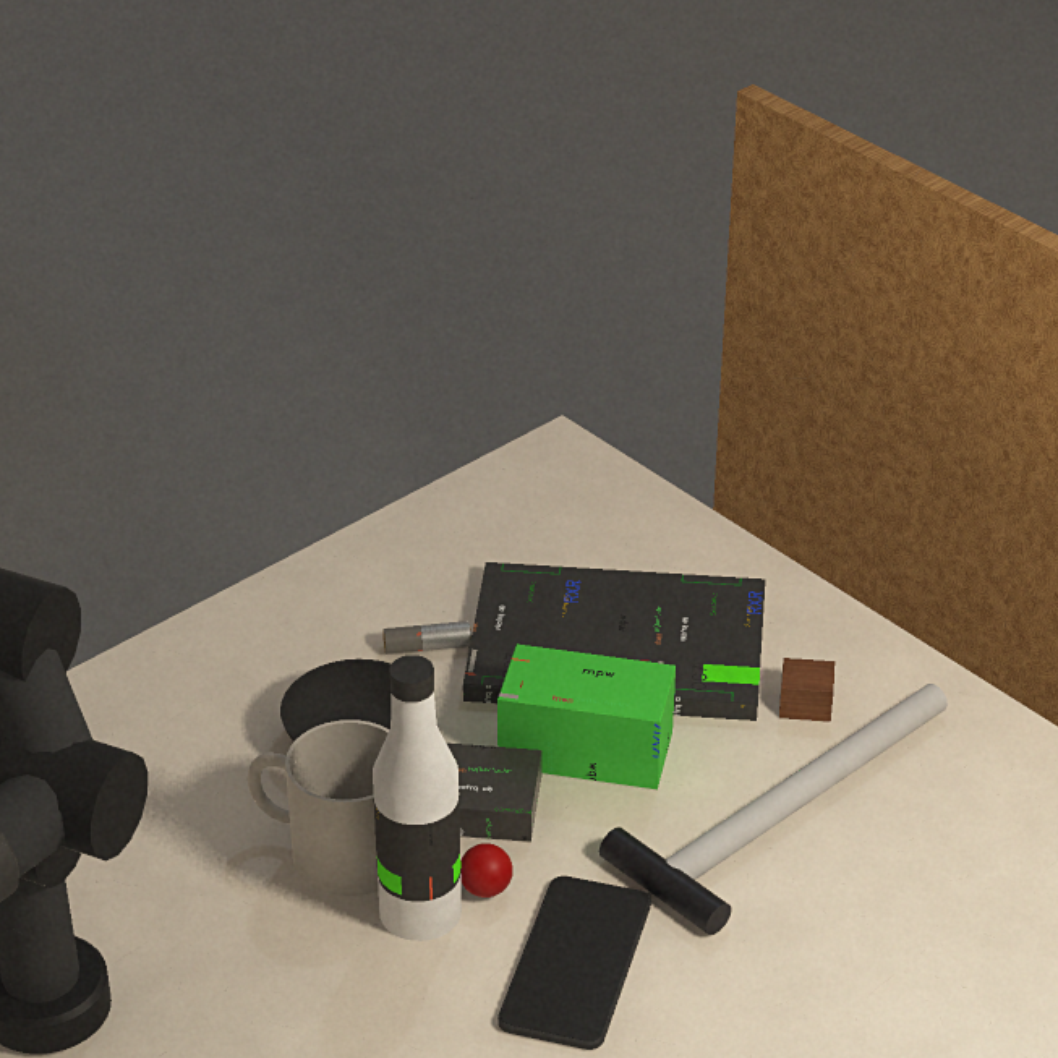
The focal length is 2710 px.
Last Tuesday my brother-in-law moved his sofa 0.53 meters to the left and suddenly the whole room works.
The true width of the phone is 0.08 meters.
